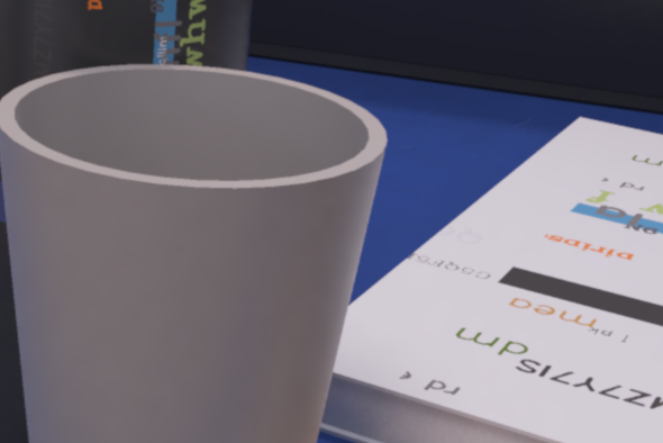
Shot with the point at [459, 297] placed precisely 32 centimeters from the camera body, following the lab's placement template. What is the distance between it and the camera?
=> 32 centimeters
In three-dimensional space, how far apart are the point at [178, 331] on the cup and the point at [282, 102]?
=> 5.1 centimeters
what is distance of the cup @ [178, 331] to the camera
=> 19.4 centimeters
